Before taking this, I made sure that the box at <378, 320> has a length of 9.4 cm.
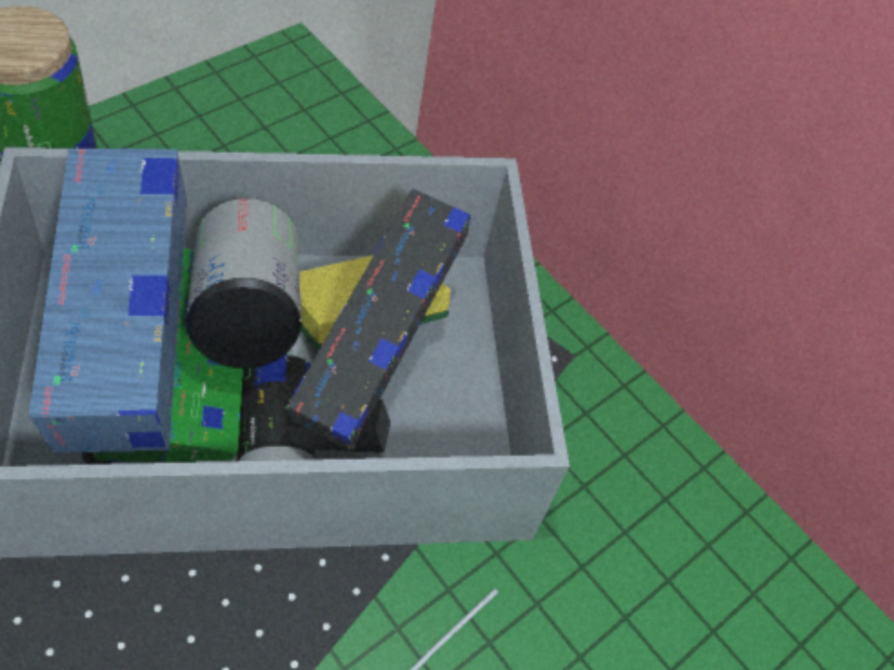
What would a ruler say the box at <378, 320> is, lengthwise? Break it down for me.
True size = 9.4 cm, as given
No estimate is needed, so the answer is 9.4 cm.
